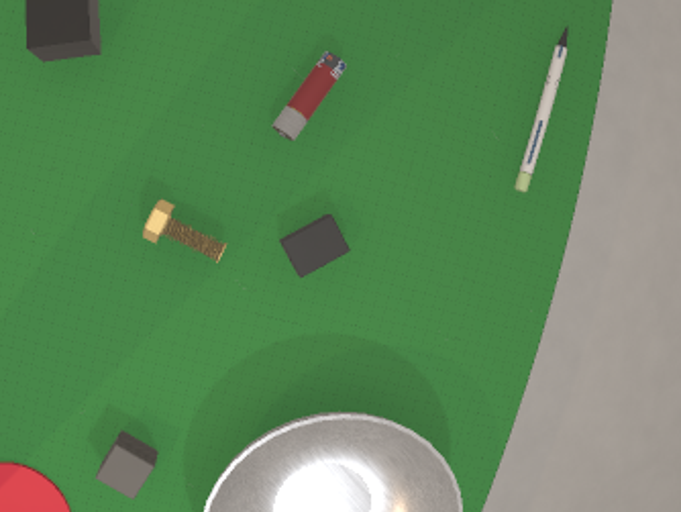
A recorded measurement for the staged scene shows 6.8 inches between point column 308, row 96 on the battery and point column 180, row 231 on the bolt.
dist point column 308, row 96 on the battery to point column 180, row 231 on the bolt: 6.8 inches
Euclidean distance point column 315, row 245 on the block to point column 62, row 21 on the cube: 12.2 inches
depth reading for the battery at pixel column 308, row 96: 23.6 inches
